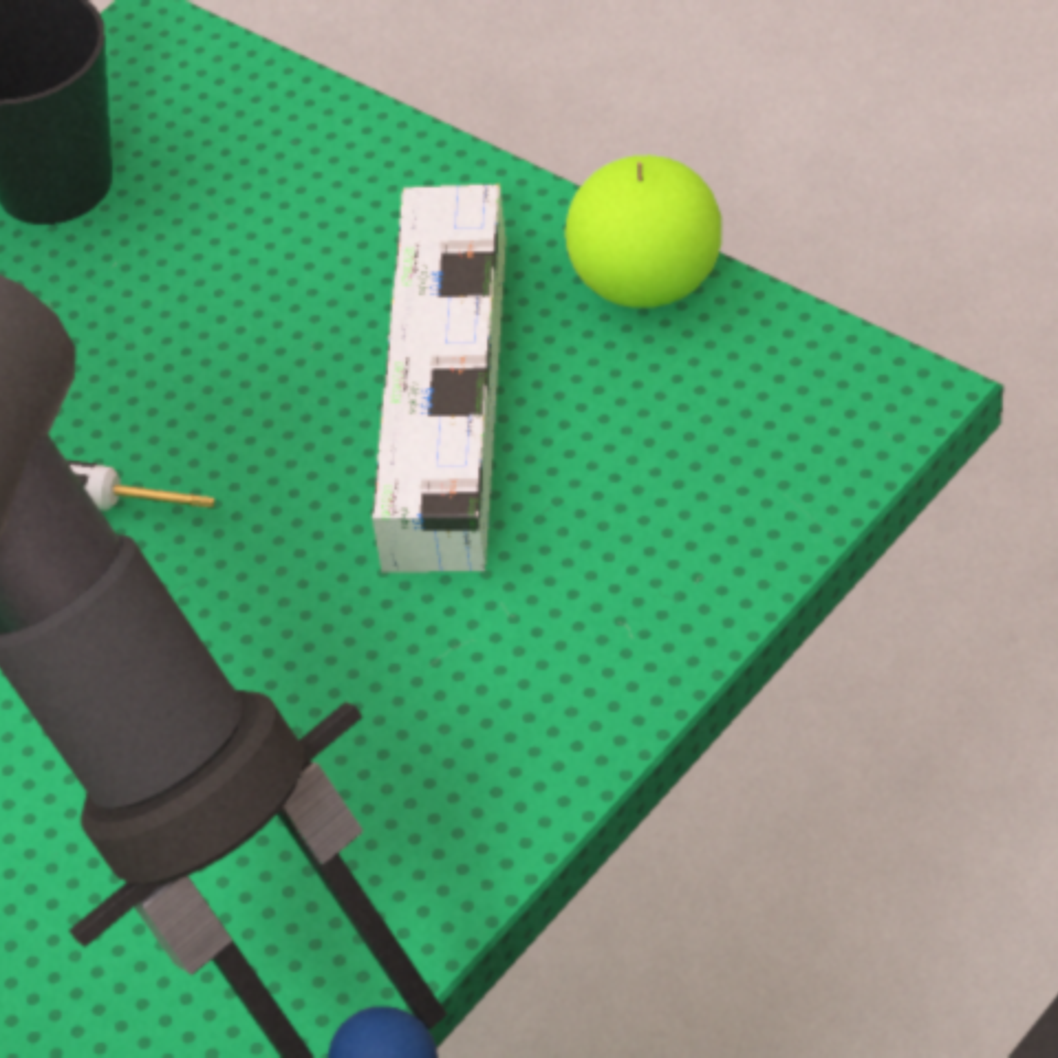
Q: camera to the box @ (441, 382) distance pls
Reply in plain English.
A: Seen from the camera, the box @ (441, 382) lies at a depth of 4.5 ft.
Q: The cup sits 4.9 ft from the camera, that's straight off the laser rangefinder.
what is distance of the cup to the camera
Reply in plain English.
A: The cup is at a depth of 4.9 ft.
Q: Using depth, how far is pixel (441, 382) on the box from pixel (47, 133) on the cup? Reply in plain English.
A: The vector from pixel (441, 382) on the box to pixel (47, 133) on the cup has a length of 0.8 ft.
